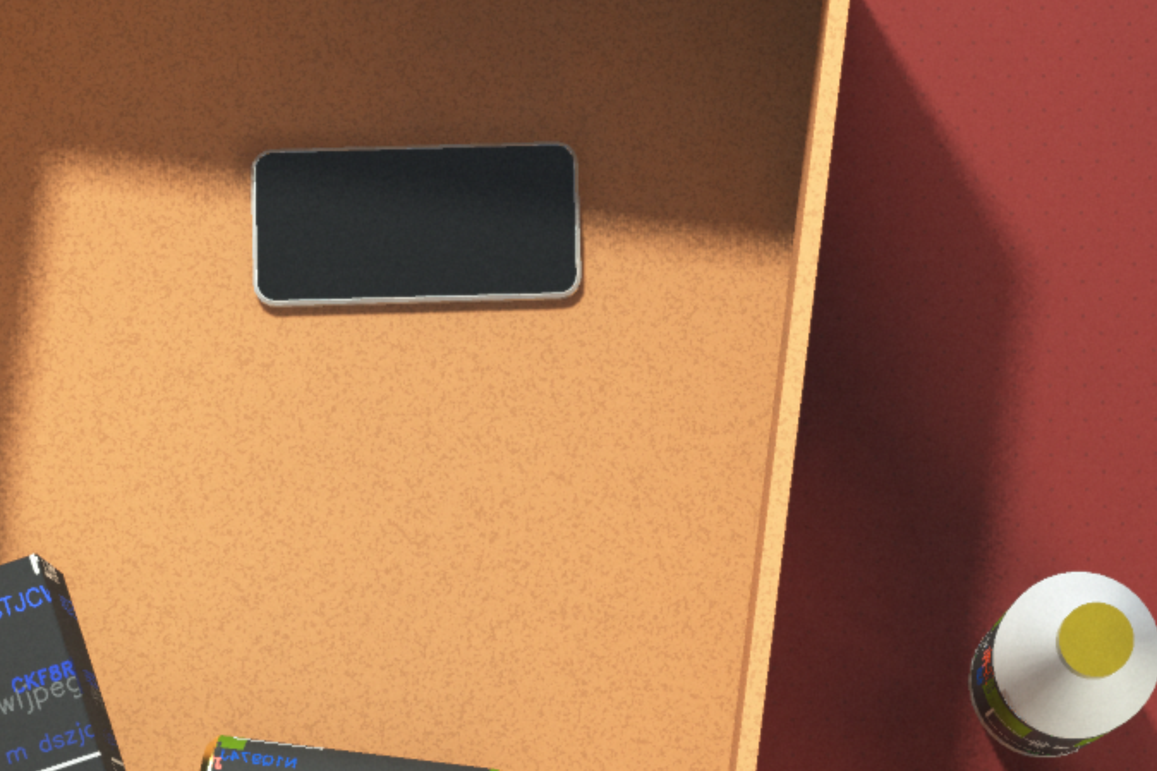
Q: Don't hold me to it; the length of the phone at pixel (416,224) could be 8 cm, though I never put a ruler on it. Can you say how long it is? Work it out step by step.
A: Depth ≈ 181.2 cm
Edge pixels: (253, 228), (579, 219)
Size in the image = √((579 − 253)² + (228 − 219)²) = 326 px
Focal length ≈ 4010 px
Physical size = depth × size in the image / focal length = 181.2 × 326 / 4010 = 14.7 cm
